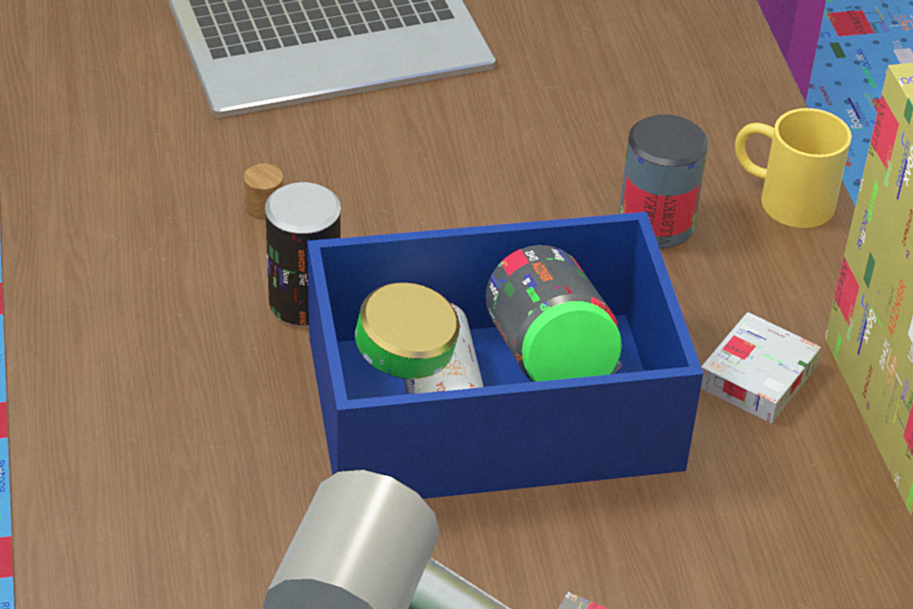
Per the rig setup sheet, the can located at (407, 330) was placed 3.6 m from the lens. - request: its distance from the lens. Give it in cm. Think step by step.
Distance ≈ 360.0 cm (your figure)
Answer: 360.0 cm
